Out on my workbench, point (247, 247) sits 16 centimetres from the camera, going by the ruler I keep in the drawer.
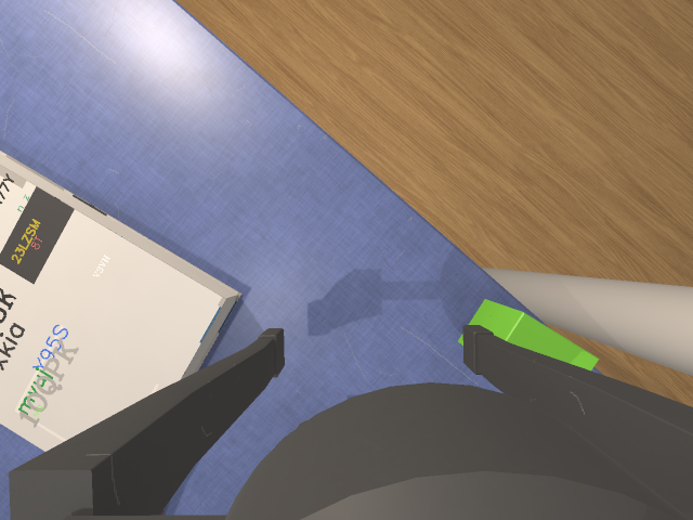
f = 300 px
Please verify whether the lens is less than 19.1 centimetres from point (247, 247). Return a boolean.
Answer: true
